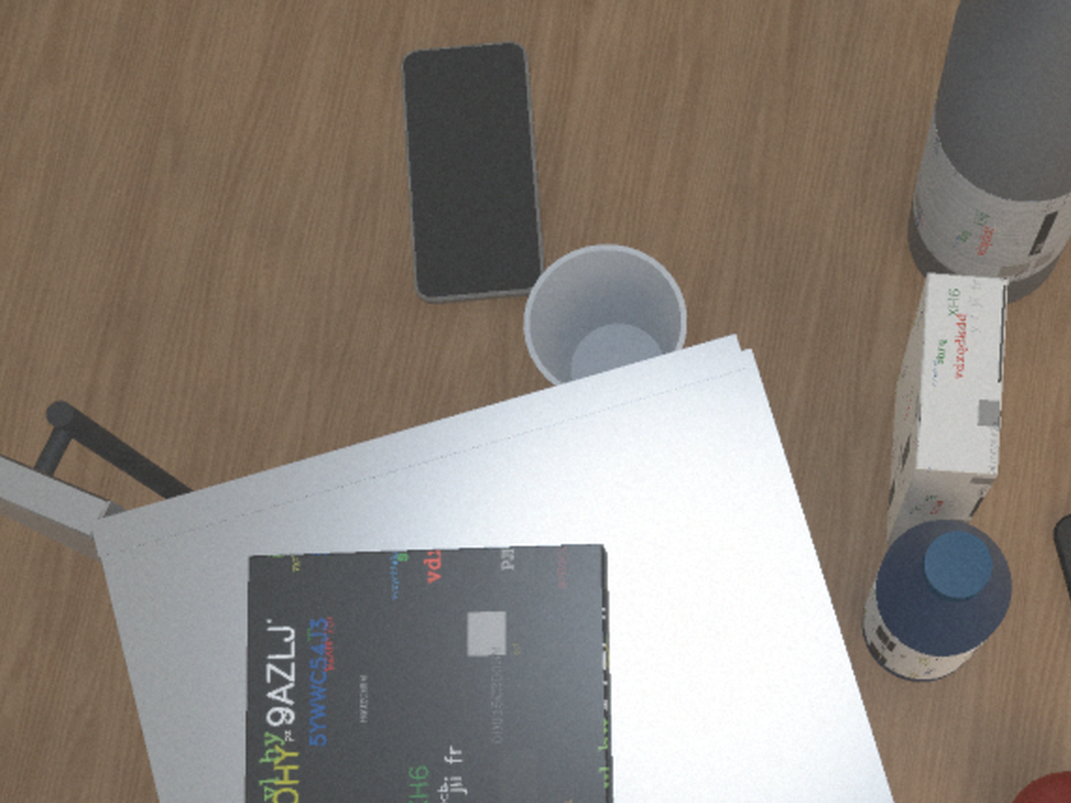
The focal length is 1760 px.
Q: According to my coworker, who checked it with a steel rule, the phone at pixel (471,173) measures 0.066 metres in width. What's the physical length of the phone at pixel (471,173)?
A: 0.138 metres
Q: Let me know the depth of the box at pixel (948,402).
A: 0.716 metres
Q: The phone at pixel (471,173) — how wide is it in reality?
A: 0.066 metres
